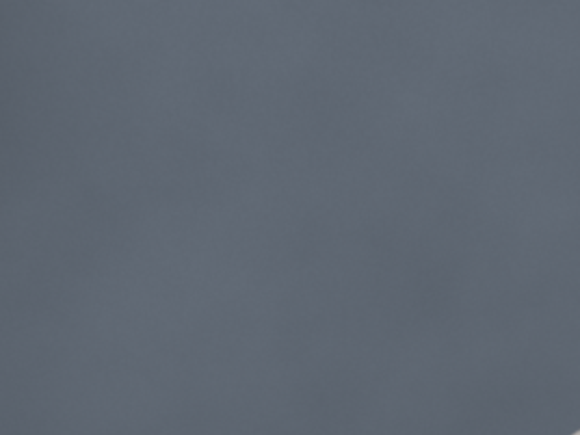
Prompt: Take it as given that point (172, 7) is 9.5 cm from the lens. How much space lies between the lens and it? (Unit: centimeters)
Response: 9.5

